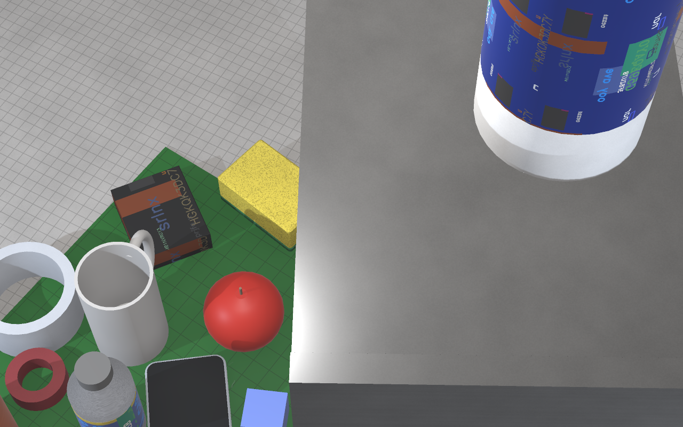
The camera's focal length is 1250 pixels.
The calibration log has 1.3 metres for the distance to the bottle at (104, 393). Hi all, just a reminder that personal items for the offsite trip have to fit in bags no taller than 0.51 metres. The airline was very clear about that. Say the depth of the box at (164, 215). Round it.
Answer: 1.53 metres
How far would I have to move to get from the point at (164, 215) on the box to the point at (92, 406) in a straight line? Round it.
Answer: 0.3 metres
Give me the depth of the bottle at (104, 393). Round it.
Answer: 1.3 metres
